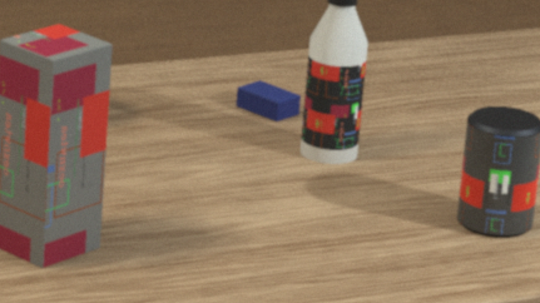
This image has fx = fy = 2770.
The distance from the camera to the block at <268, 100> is 9.5 feet.
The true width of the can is 0.2 feet.
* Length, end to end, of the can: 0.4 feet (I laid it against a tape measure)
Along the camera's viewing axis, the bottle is 8.8 feet out.
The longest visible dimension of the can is 0.4 feet.
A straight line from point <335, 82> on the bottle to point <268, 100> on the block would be 0.5 feet long.
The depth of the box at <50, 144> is 7.8 feet.
